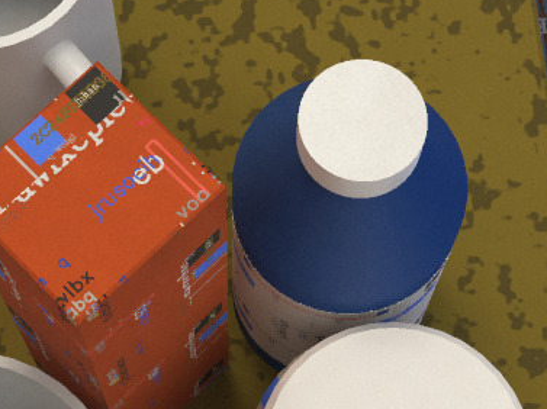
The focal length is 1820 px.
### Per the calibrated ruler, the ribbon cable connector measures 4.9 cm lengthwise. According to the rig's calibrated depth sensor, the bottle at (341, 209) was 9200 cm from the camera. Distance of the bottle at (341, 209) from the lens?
It looks closer to 43.7 cm, so I'd double-check that 9200 cm.

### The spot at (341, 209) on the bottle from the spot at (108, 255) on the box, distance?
7.5 cm.

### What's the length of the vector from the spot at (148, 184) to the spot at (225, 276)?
7.7 cm.

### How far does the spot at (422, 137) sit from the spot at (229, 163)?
17.5 cm.

